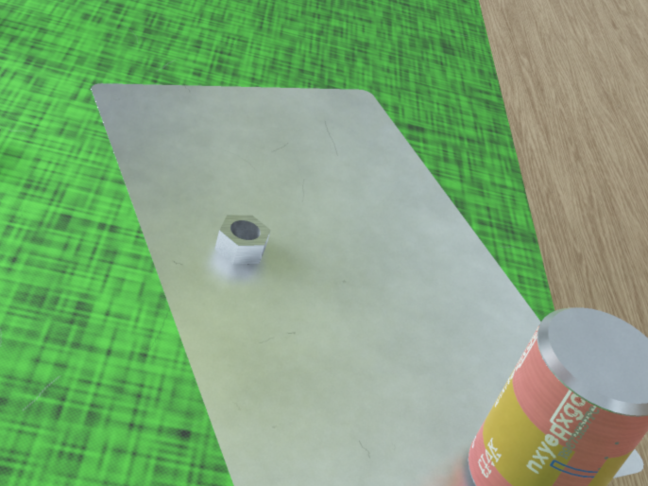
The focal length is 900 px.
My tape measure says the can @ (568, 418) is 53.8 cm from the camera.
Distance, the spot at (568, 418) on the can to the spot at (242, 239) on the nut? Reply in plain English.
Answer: 30.3 cm
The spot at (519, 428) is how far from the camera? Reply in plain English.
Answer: The camera is 56.9 cm from the spot at (519, 428).
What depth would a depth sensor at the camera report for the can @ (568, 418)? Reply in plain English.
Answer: I'll go with the given 53.8 cm.
